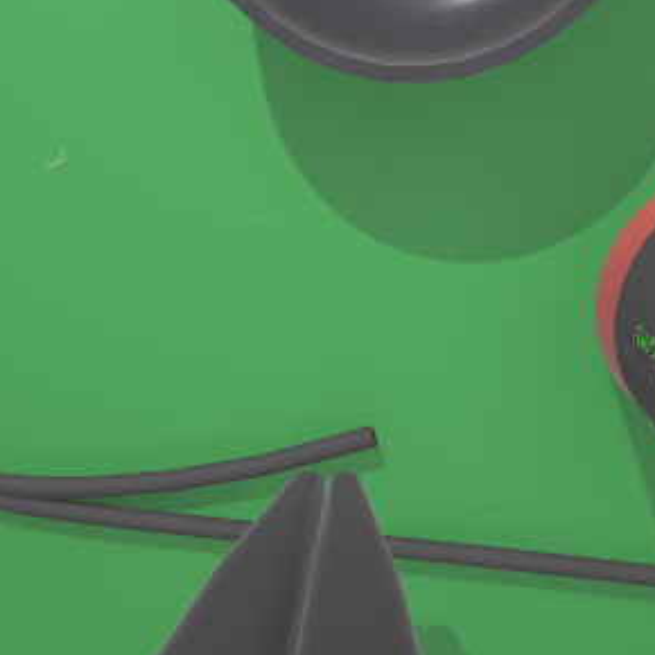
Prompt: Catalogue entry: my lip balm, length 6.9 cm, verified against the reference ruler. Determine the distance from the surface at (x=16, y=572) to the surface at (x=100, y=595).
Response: The distance is about 2.4 cm.

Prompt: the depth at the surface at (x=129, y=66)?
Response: Roughly 14.8 cm from the viewpoint.

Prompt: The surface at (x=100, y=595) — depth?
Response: 18.9 cm from the camera.

